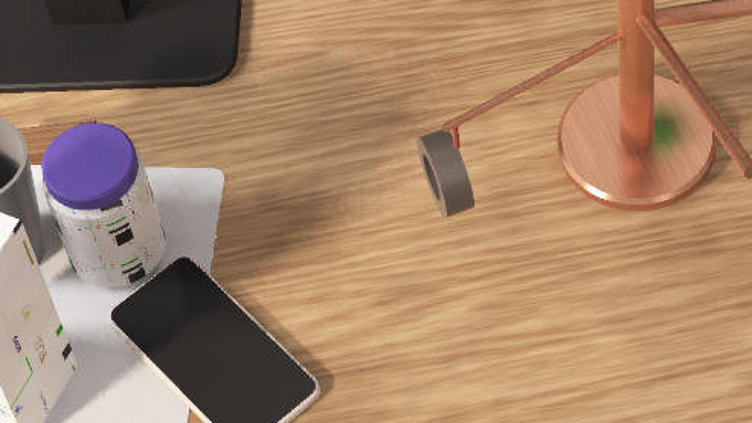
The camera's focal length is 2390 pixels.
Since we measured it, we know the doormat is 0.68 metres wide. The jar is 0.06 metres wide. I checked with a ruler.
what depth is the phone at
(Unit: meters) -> 1.47 metres
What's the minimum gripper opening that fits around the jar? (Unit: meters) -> 0.06 metres
